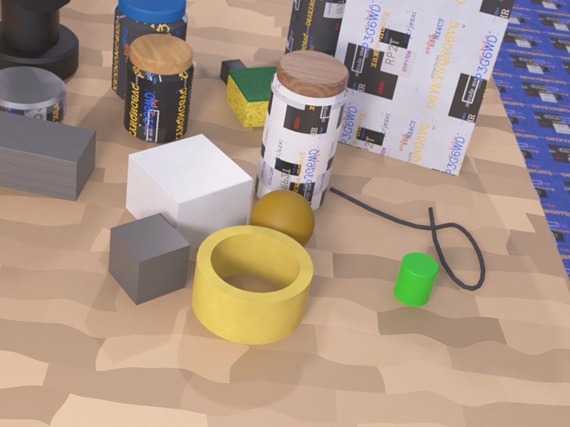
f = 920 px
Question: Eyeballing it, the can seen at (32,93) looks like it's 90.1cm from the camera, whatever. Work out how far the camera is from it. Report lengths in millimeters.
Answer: 956 millimetres

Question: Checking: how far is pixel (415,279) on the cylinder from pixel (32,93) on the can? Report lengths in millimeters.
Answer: 442 millimetres

